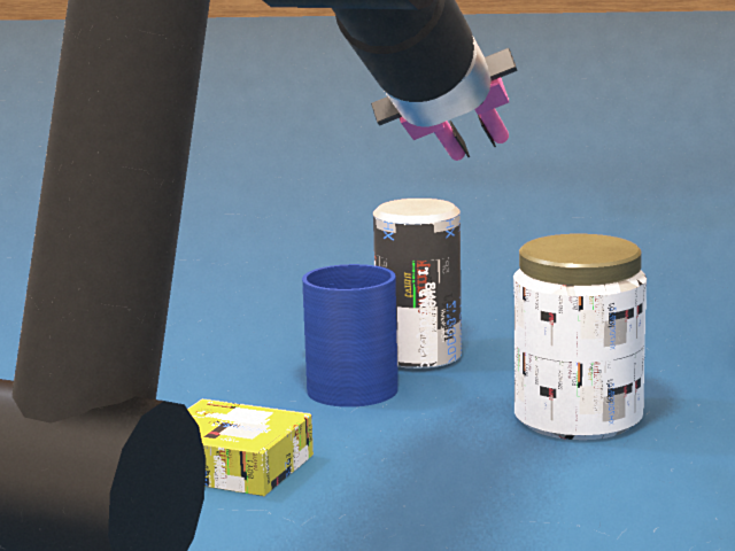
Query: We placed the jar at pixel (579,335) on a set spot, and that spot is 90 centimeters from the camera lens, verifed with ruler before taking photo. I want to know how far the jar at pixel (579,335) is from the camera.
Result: 90 centimeters
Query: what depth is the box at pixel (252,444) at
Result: 86.1 centimeters
